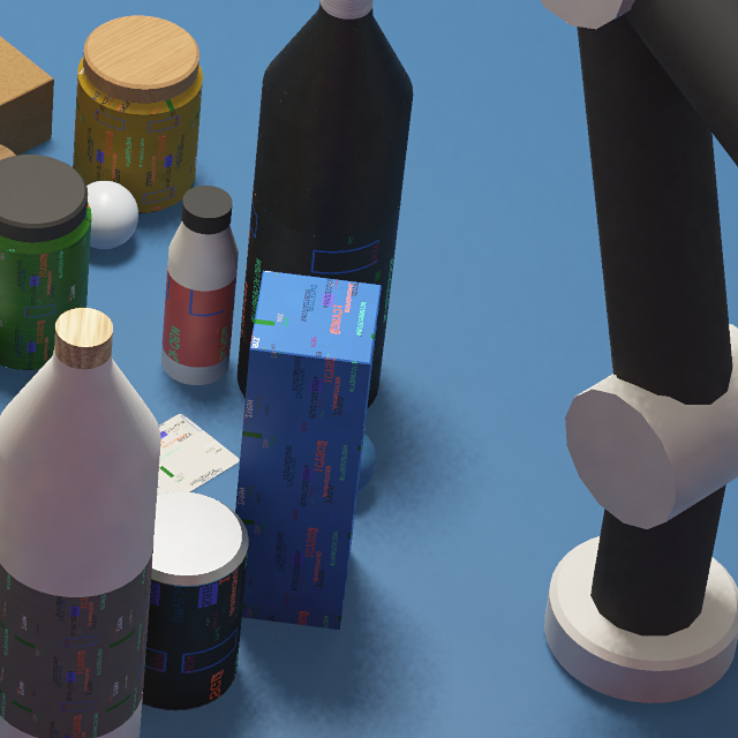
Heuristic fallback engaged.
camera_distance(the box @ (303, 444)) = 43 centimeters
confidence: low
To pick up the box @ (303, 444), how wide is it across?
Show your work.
Distance ≈ 250.1 cm
Edge pixels: (241, 443), (361, 457)
Apparent size = √((361 - 241)² + (457 - 443)²) = 121 px
Focal length ≈ 4460 px
Physical size = distance · apparent size / focal length = 250.1 · 121 / 4460 = 6.8 cm
